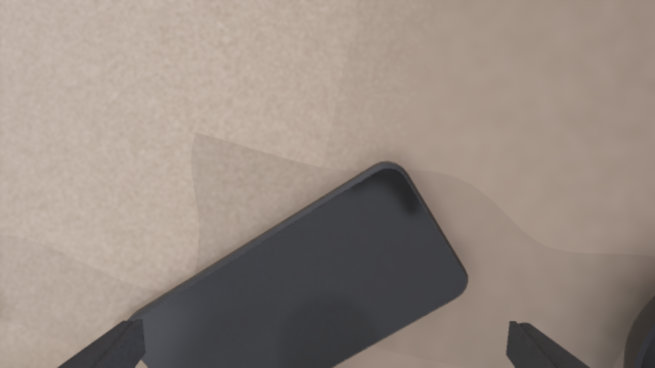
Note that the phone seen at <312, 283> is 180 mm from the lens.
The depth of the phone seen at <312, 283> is 180 mm.
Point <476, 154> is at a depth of 176 mm.
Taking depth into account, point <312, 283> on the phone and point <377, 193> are 50 mm apart.
